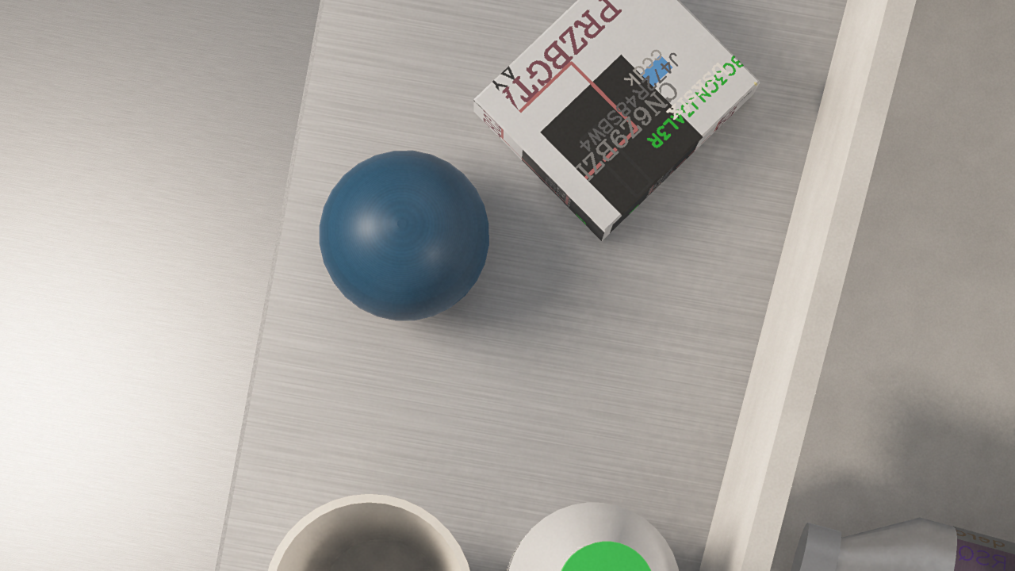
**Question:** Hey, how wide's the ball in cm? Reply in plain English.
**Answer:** Somewhere near 6.5 cm.

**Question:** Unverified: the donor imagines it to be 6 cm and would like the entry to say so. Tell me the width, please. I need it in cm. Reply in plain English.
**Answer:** Around 6.5 cm across.

